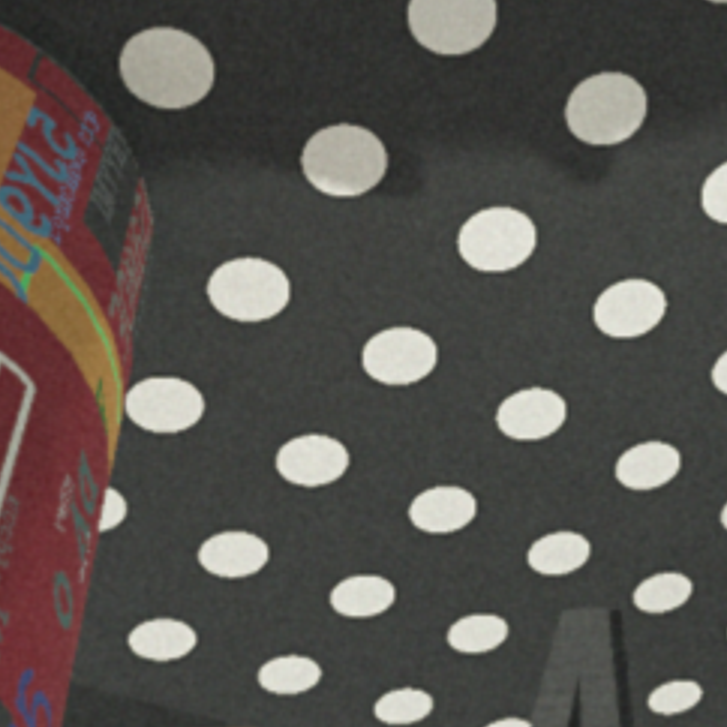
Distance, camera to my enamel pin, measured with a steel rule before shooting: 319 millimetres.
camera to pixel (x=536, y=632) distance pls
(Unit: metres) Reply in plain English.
Pixel (x=536, y=632) is at a depth of 0.223 metres.
